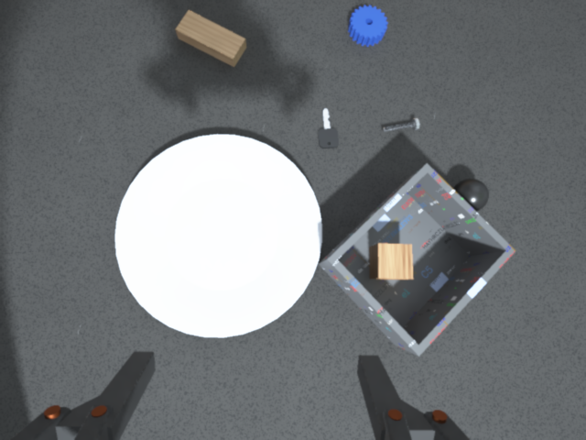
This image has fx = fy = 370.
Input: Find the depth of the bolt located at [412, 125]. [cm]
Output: 45 cm.
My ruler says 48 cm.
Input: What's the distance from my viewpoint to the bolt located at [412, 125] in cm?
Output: 48 cm.
